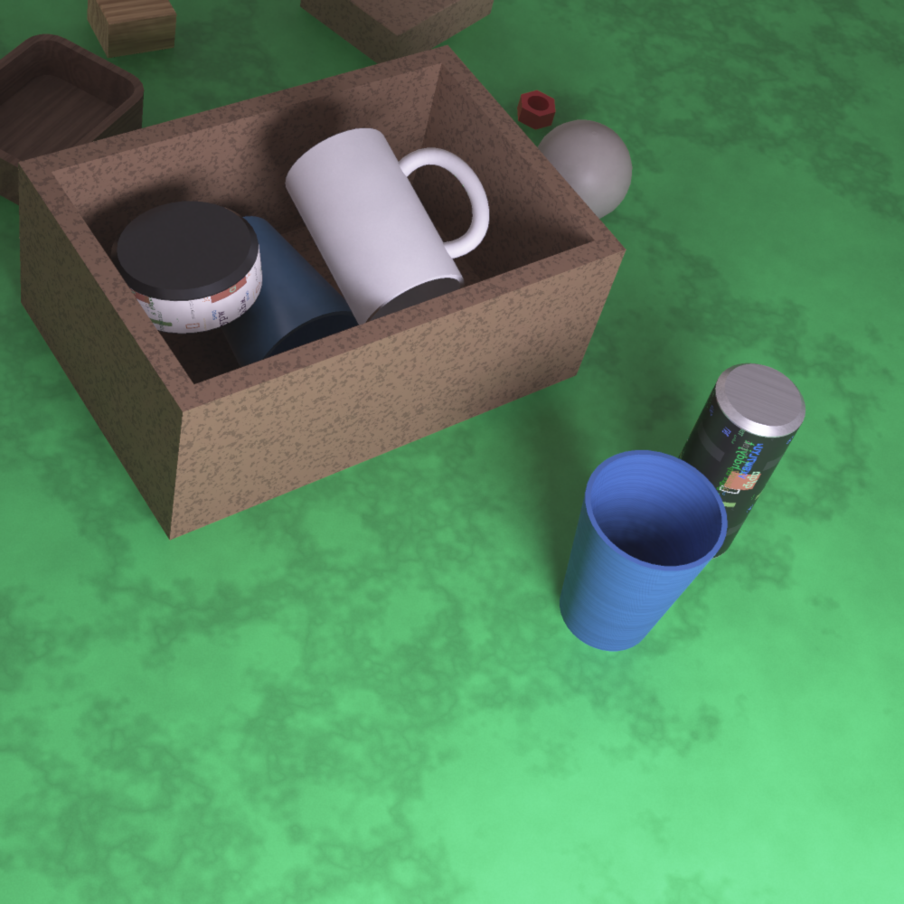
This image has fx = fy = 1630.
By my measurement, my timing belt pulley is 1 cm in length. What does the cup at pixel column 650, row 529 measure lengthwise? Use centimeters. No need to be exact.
Around 12 cm
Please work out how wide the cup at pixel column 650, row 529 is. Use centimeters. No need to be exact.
Around 7 cm
